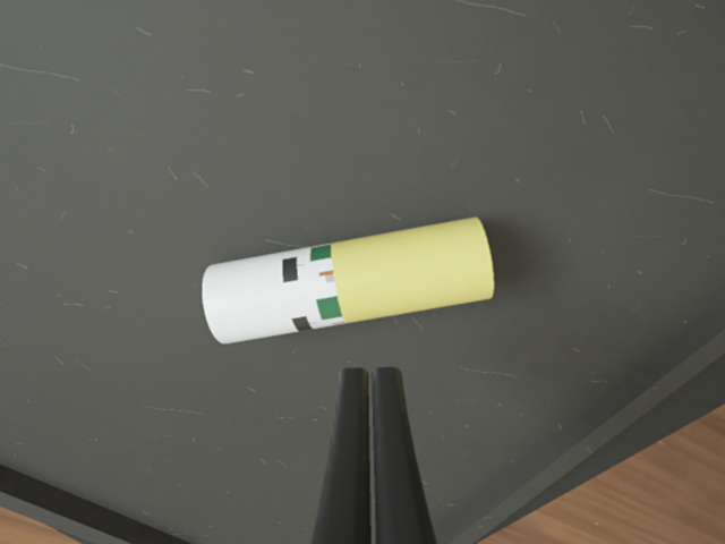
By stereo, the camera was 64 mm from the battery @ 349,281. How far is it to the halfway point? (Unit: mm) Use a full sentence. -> That would be 32 mm.
